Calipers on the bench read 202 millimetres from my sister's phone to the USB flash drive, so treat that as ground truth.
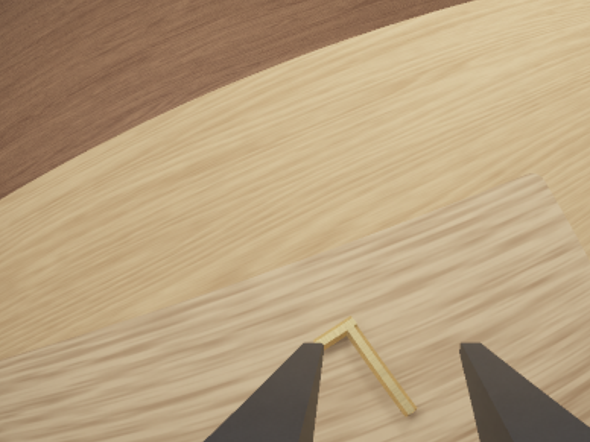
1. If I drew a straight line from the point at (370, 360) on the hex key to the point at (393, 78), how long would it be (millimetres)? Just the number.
235
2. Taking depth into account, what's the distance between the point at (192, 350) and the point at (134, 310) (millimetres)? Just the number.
55
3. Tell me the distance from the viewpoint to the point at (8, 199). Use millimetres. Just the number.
362
